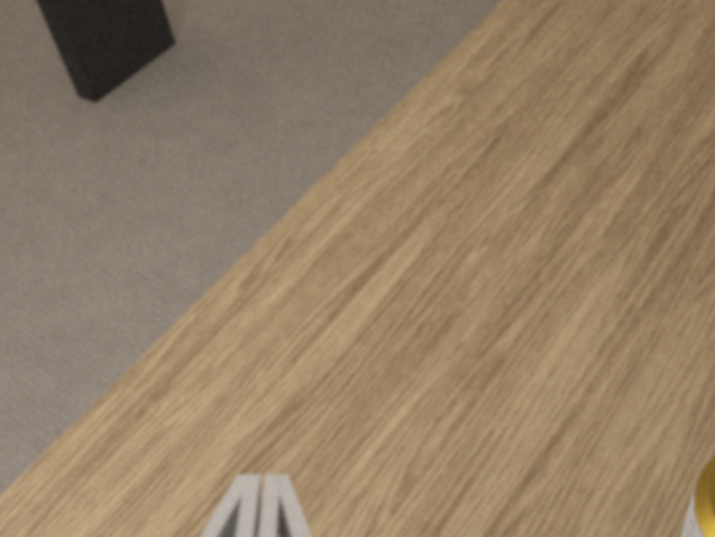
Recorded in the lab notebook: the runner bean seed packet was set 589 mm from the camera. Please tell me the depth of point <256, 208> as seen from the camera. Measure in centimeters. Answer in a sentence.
Seen from the camera, point <256, 208> lies at a depth of 180.6 centimetres.
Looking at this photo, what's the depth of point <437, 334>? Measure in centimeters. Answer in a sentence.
The distance between the lens and point <437, 334> is 50.5 centimetres.
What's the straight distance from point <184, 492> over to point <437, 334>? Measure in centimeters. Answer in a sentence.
Taking depth into account, point <184, 492> and point <437, 334> are 17 centimetres apart.
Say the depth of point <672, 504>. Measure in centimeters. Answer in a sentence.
The camera sees point <672, 504> at a depth of 41.3 centimetres.
